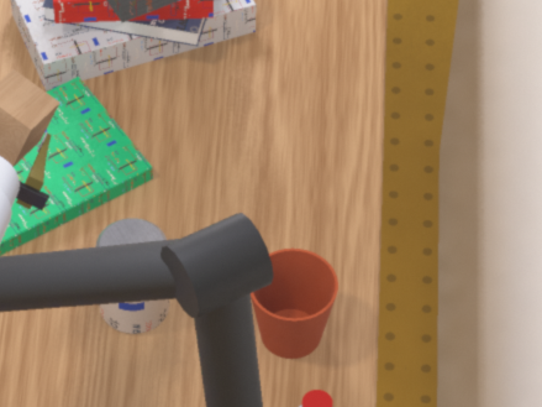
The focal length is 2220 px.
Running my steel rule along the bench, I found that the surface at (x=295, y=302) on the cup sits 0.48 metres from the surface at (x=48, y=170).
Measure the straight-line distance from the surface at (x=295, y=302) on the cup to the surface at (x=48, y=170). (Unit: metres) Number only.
0.48

